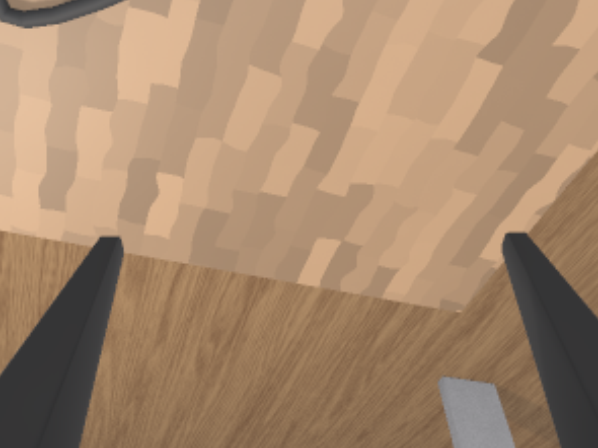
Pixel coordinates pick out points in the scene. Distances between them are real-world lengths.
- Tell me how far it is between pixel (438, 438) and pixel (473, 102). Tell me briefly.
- Straight-line distance, pixel (438, 438) to pixel (473, 102): 2.325 metres.
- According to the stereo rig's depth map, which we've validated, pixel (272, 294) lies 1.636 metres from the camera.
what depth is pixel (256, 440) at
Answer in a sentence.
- Pixel (256, 440) has a depth from the camera of 2.281 metres.
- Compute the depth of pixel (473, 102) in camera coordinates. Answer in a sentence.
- The depth of pixel (473, 102) is 0.21 metres.
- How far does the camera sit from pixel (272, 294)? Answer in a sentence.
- The camera is separated from pixel (272, 294) by 1.636 metres.
